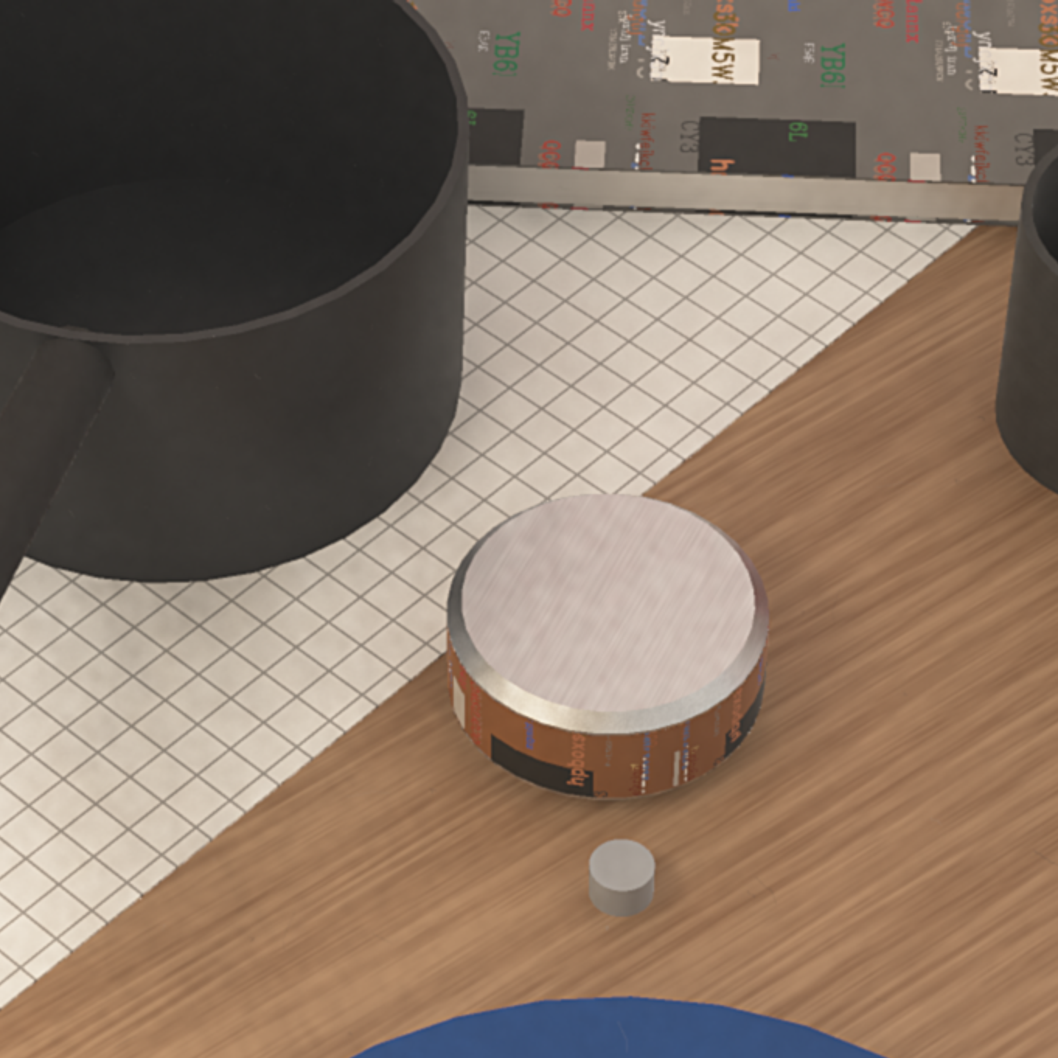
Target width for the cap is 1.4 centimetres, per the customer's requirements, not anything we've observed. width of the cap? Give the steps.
Depth: about 104.5 cm
Edge pixels: (589, 877), (653, 877)
Size in the image = 653 - 589 = 64 px
Focal length: about 4090 px
Real size = depth * size in the image / focal length = 104.5 * 64 / 4090 = 1.6 cm
